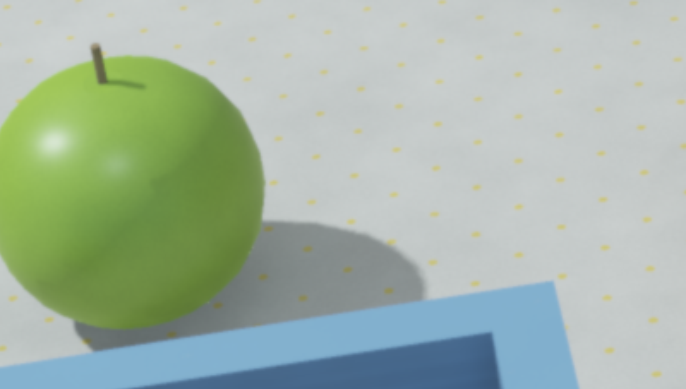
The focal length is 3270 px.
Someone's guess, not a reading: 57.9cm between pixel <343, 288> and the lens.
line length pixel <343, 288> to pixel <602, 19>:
13.4cm
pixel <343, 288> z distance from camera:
79.7cm
